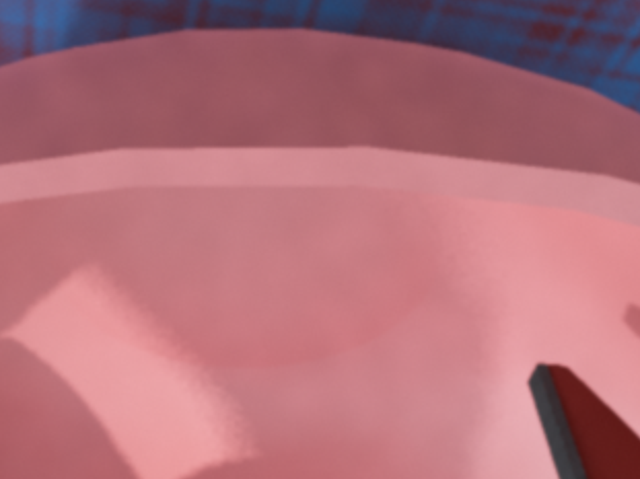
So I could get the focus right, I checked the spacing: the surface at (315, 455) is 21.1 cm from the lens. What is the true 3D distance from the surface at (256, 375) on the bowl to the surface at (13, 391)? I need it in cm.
5.7 cm

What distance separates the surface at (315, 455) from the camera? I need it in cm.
21.1 cm

